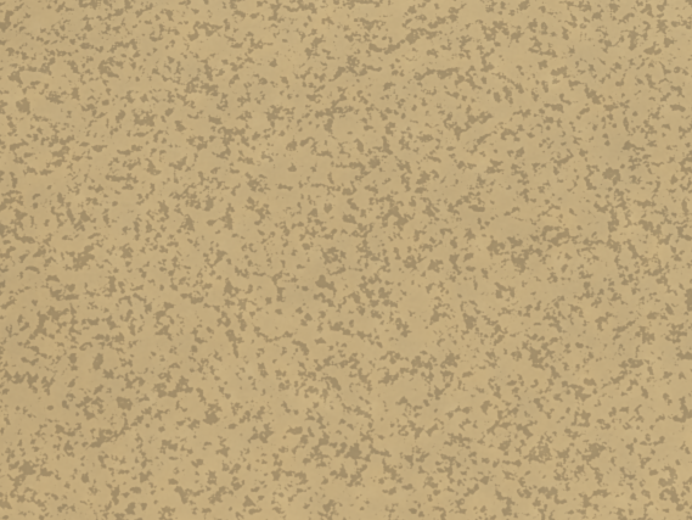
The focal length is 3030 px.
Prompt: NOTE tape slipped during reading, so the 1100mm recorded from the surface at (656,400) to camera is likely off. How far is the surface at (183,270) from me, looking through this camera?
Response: about 423mm

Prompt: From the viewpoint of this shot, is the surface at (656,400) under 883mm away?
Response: yes

